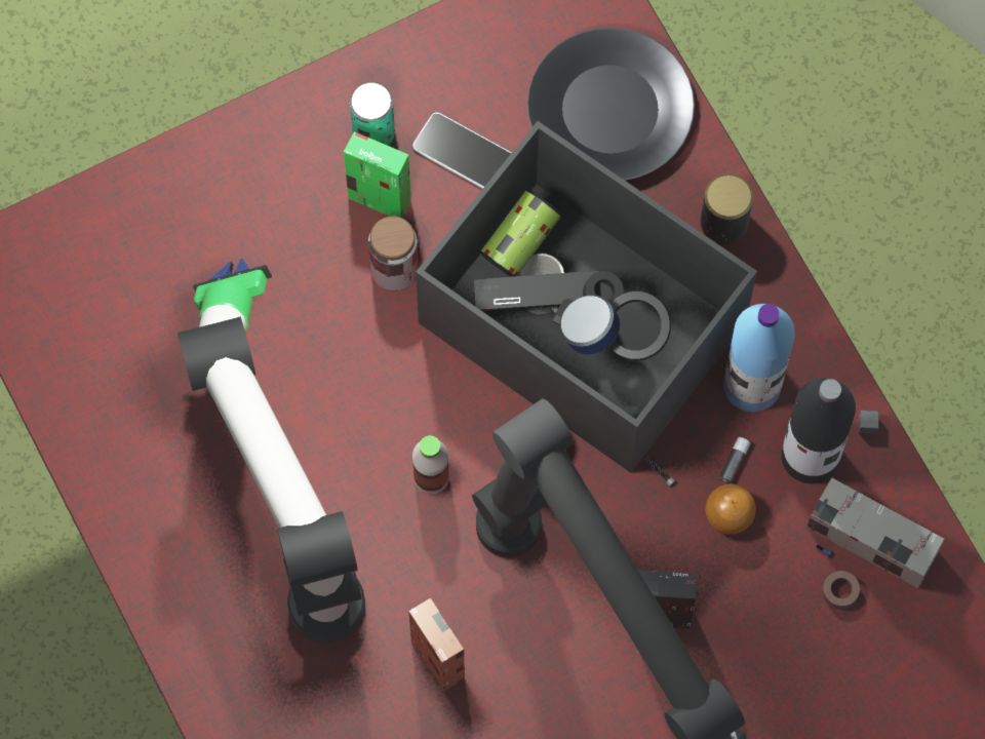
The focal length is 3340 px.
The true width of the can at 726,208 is 0.07 metres.
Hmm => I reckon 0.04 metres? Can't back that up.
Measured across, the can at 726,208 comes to 0.07 metres.
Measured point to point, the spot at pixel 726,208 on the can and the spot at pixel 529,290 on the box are 0.33 metres apart.
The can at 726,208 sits 5.04 metres from the camera.
